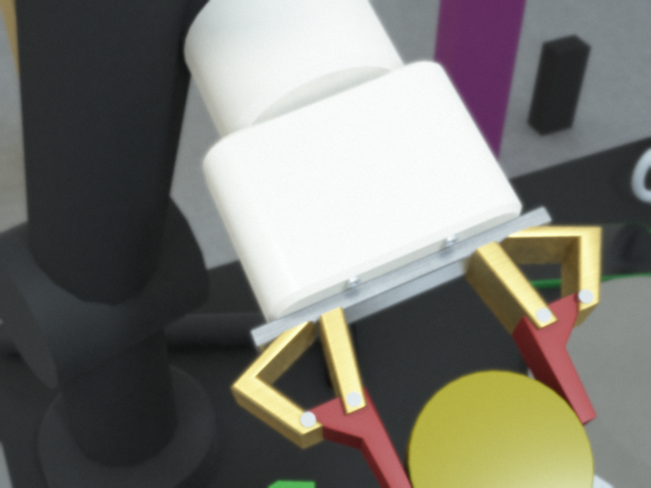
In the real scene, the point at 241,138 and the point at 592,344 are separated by 0.491 meters, point to point.
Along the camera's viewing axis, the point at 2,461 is 1.465 meters out.
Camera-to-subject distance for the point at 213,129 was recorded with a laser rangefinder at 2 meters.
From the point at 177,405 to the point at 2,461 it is 0.896 meters.
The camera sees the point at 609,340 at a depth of 0.664 meters.
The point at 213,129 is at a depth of 2 meters.
